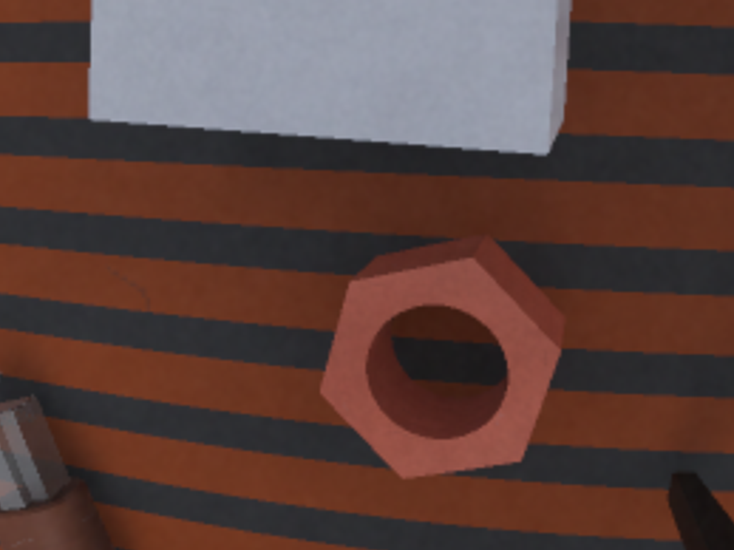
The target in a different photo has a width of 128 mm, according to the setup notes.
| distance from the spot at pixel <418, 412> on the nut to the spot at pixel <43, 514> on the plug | 60 mm |
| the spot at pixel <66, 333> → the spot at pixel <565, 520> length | 78 mm |
